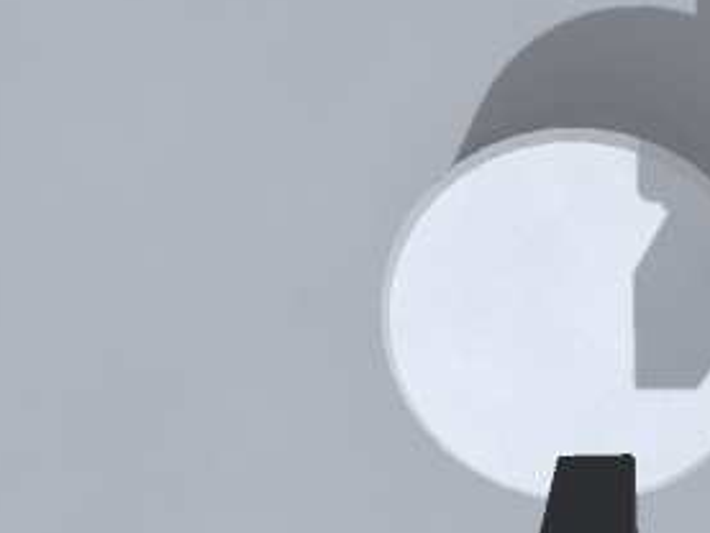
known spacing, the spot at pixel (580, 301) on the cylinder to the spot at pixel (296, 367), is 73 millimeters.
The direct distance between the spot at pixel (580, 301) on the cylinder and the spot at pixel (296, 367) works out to 73 millimeters.
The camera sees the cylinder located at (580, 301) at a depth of 160 millimeters.
